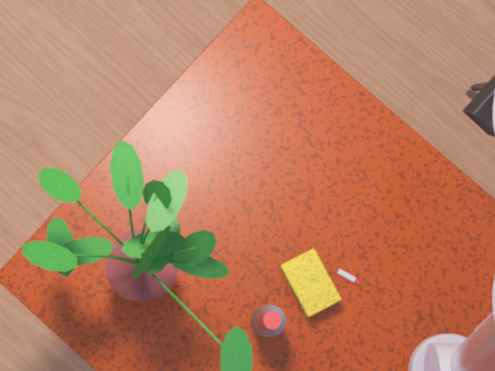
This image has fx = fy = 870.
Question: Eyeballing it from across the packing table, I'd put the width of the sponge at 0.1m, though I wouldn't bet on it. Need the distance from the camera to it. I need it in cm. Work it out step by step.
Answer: Physical span ≈ 7.3 cm
Opposite edges: (292, 292), (327, 273)
Span in pixels = sqrt((327 - 292)^2 + (292 - 273)^2) = 40 px
Depth = focal length * physical span / span in pixels = 870 * 7.3 / 40 = 158.8 cm
